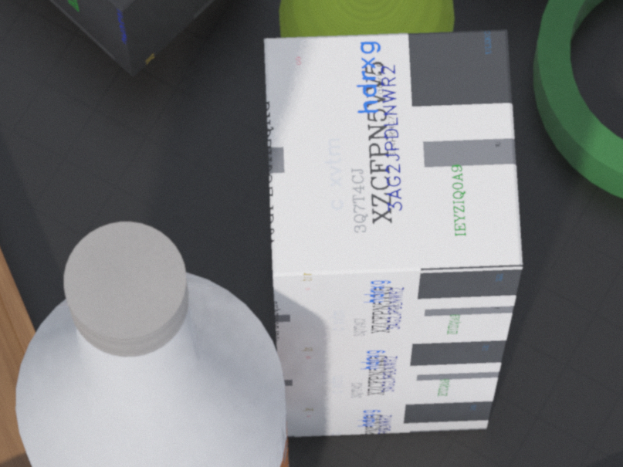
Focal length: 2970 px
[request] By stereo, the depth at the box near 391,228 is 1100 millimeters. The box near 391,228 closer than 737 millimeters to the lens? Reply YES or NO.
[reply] NO.
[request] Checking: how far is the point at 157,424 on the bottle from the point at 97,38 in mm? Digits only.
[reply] 388
